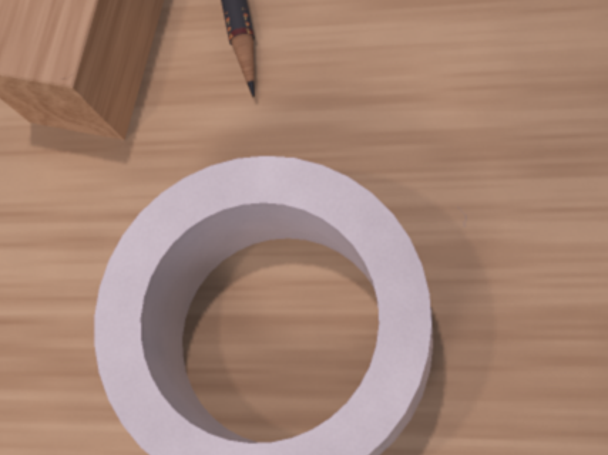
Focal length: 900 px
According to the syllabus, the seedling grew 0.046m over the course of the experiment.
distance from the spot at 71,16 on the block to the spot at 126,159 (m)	0.063
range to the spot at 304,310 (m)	0.325
